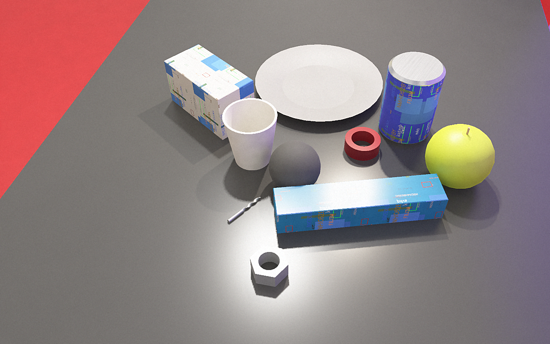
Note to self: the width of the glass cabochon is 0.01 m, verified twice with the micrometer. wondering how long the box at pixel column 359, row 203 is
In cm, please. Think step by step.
Depth ≈ 59.6 cm
Endpoints: (274, 210), (446, 195)
Span in the image = √((446 - 274)² + (210 - 195)²) = 173 px
Focal length ≈ 500 px
True span = depth × span in the image / focal length = 59.6 × 173 / 500 = 20.6 cm
